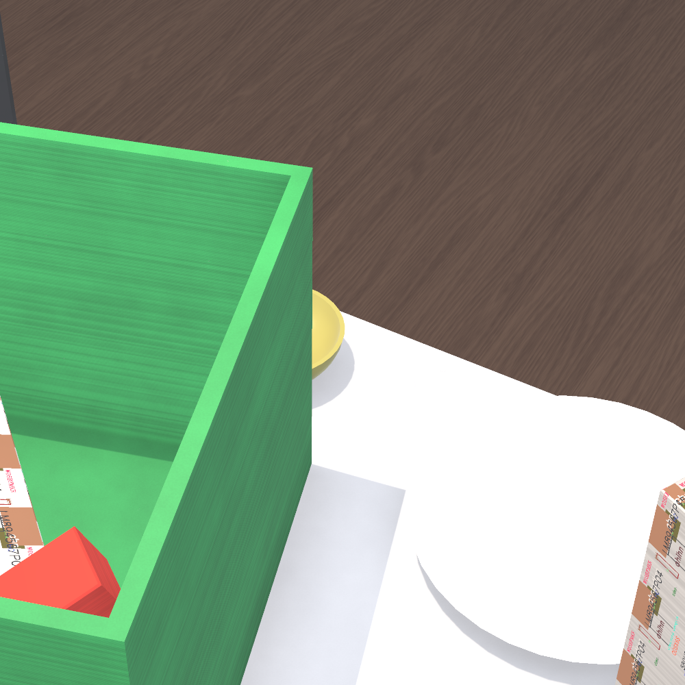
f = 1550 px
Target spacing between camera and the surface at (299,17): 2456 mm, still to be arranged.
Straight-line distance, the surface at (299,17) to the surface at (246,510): 2449 mm.
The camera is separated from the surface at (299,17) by 3094 mm.
